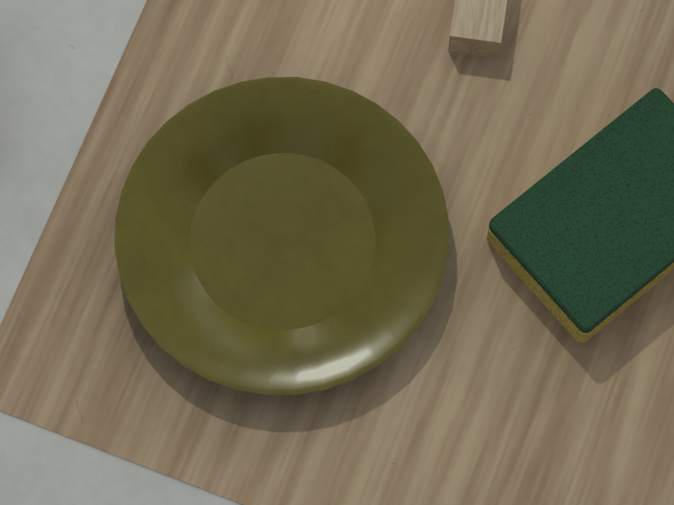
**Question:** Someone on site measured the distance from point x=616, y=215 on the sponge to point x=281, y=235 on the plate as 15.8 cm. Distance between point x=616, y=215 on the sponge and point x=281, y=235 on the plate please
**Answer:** 15.8 cm

